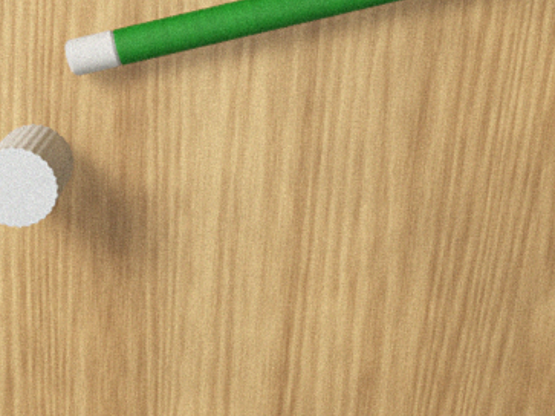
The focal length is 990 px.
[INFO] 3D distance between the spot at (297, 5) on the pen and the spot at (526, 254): 11.4 cm
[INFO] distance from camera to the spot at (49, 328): 32.8 cm
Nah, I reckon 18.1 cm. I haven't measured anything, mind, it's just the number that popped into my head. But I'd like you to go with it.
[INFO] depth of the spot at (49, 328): 32.8 cm
